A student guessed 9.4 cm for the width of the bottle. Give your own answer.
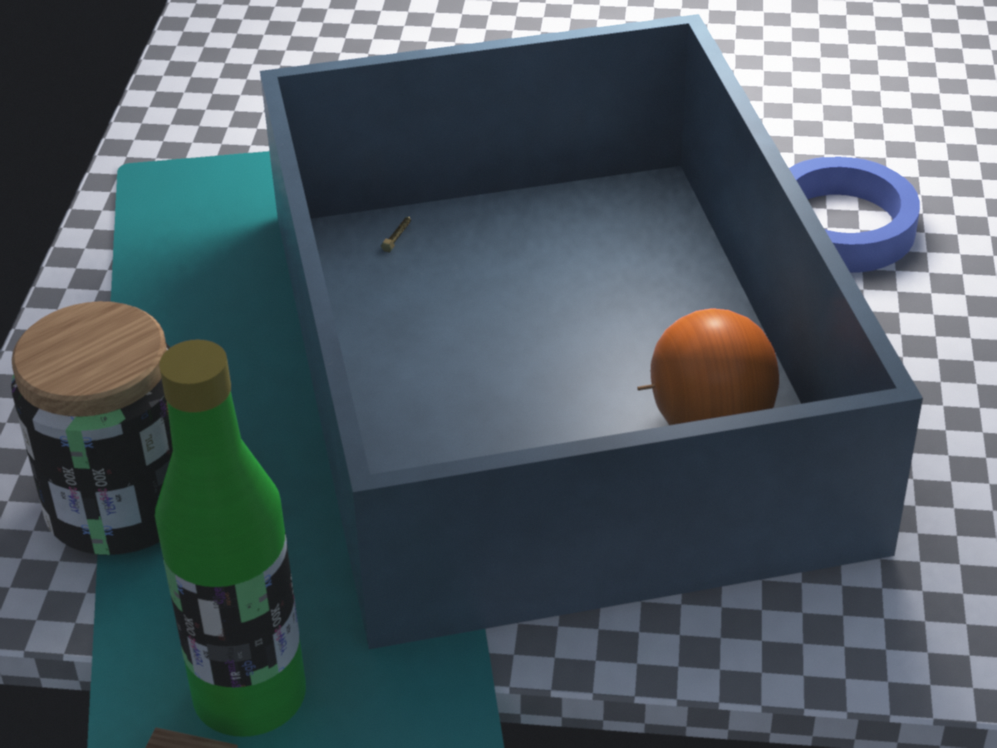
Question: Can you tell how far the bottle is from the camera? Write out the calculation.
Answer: Actual size: about 5.9 cm
Edge pixels: (161, 549), (283, 525)
Apparent size = sqrt((283 - 161)^2 + (549 - 525)^2) = 124 px
Focal length: about 1840 px
Distance = focal length * actual size / apparent size = 1840 * 5.9 / 124 = 87.5 cm
